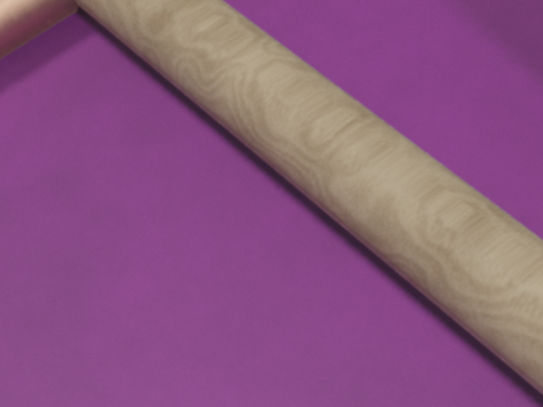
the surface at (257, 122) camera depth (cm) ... 33.1
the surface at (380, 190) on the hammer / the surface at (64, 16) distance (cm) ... 12.5
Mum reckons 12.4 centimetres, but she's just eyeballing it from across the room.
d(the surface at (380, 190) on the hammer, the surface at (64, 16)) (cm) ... 12.5
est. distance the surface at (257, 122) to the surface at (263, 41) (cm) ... 2.4
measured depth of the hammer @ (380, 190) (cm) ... 30.7
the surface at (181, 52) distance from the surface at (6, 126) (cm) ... 5.6
